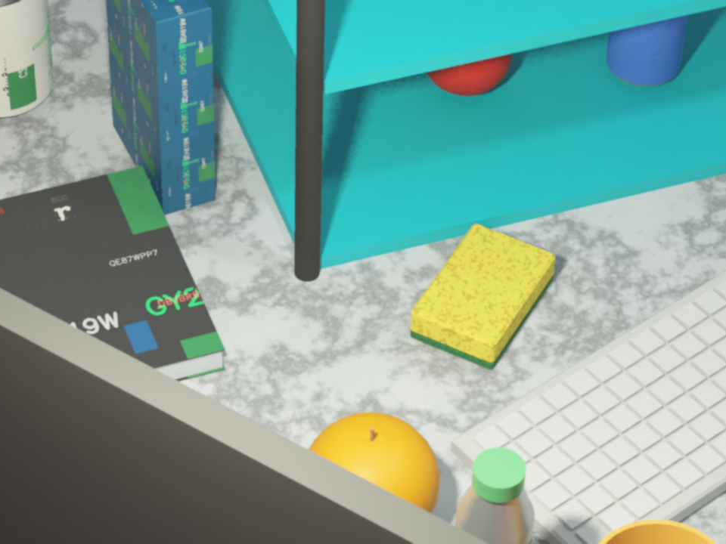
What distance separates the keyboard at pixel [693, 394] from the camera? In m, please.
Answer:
1.78
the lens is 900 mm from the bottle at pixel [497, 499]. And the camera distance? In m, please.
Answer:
0.9
